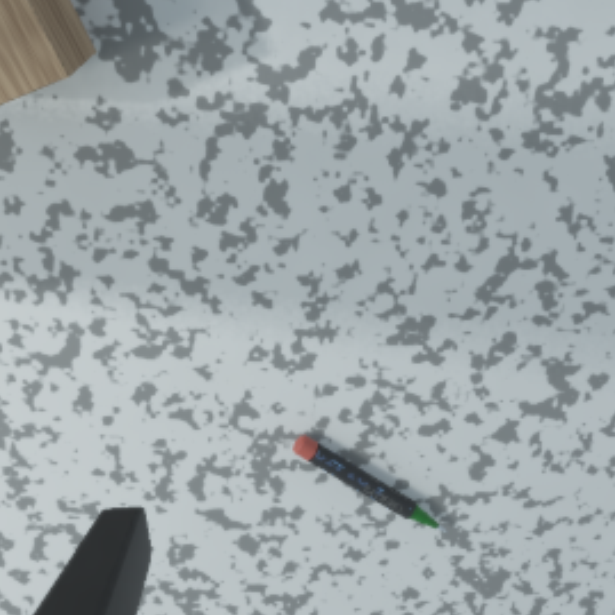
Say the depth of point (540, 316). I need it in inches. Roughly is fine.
15in
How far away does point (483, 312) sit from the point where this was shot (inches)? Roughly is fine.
15in
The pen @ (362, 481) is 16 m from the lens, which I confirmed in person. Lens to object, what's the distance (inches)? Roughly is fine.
That 16 m doesn't fit this picture. I'd estimate 16in.
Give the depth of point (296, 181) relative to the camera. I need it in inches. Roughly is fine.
14in
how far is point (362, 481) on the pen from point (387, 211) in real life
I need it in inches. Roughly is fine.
5in
